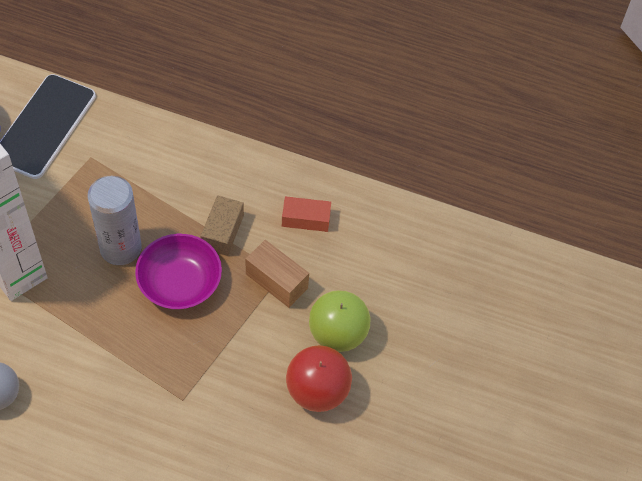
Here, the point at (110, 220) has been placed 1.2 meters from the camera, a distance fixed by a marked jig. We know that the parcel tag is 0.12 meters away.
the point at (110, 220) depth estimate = 1.2 meters
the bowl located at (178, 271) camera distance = 1.28 meters
